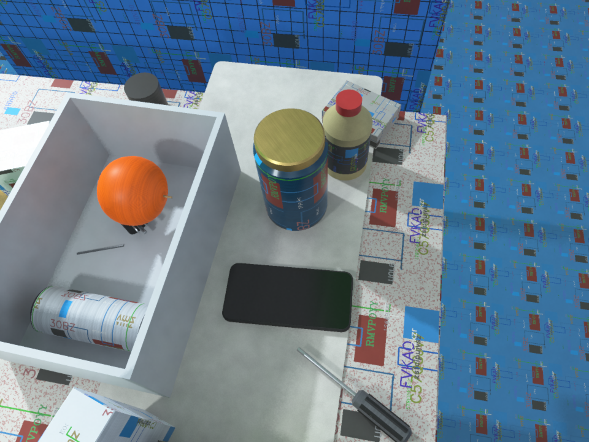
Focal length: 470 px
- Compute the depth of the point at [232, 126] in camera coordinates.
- 68.4 cm
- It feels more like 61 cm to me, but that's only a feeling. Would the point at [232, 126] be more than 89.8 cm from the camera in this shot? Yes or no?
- no
